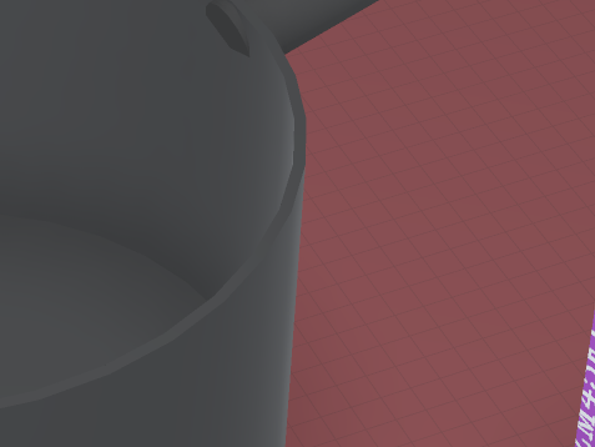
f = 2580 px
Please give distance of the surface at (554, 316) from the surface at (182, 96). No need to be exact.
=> 5 inches
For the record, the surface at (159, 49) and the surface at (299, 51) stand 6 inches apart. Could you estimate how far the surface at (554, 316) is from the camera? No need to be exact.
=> 32 inches
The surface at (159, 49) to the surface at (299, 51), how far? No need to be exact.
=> 6 inches
